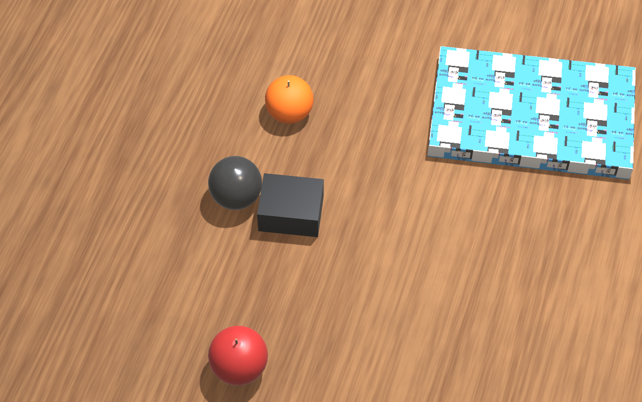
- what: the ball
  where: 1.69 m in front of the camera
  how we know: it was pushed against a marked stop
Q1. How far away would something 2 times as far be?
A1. Going by the figure you gave, it's 3.38 m.

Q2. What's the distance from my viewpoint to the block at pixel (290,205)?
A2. The camera is 1.7 m from the block at pixel (290,205).

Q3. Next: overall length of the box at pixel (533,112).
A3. It's 0.26 m long.

